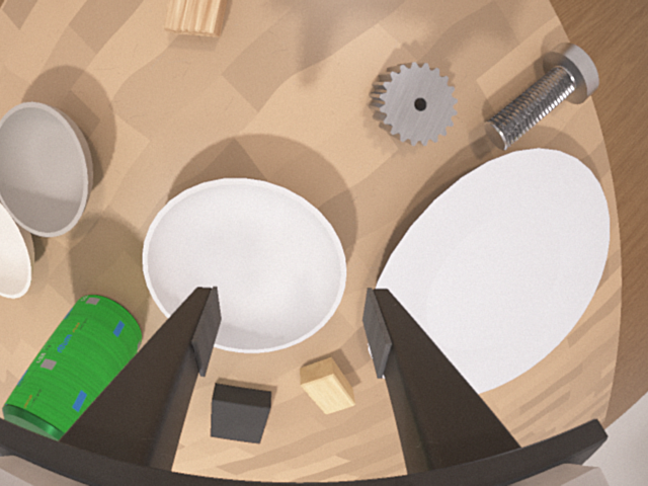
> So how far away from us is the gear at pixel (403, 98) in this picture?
0.148 m
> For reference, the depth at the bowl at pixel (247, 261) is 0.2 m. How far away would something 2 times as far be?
0.4 m
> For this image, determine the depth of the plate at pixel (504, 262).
0.222 m
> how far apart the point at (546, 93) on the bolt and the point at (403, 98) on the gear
0.093 m
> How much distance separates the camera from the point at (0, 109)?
0.13 m
